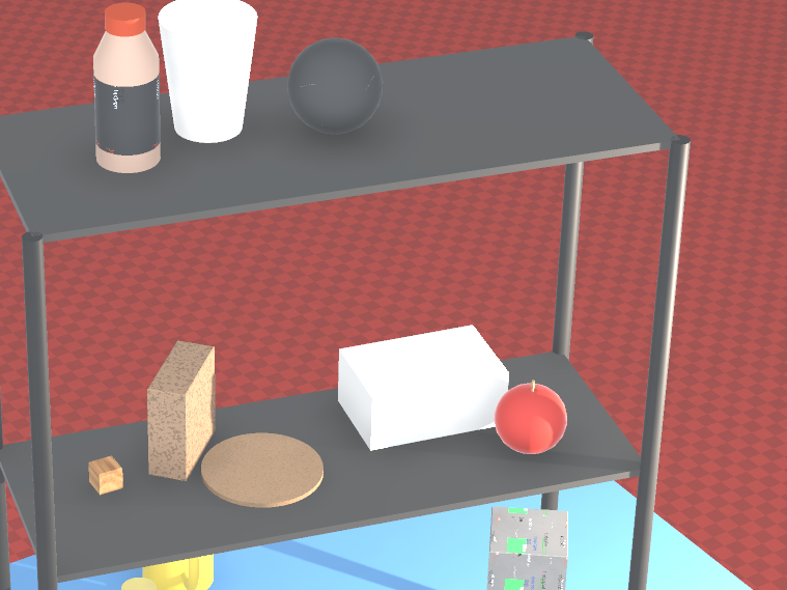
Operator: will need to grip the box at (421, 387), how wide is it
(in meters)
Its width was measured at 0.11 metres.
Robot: 0.11 metres
